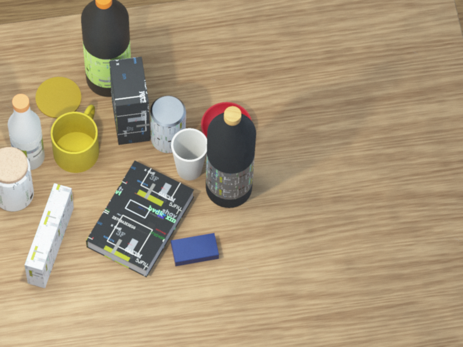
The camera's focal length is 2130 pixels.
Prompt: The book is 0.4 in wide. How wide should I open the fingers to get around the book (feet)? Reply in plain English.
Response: That 0.4 in doesn't fit this picture. I'd estimate 0.4 feet.

